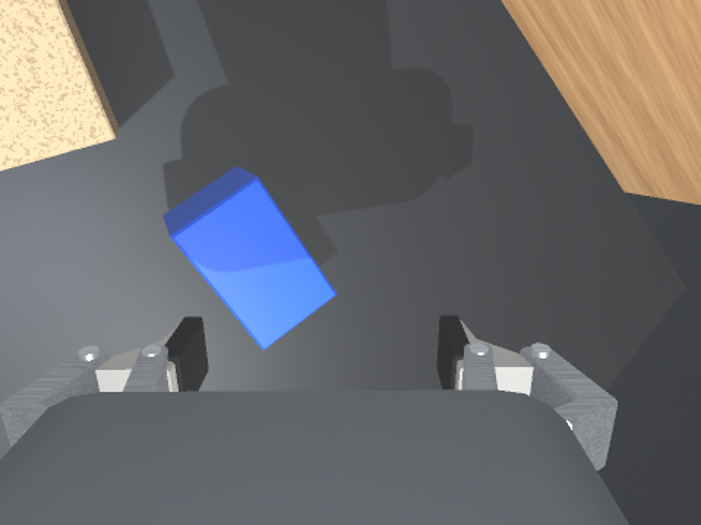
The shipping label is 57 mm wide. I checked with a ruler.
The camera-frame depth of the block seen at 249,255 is 226 mm.
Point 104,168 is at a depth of 239 mm.
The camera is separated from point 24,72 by 145 mm.
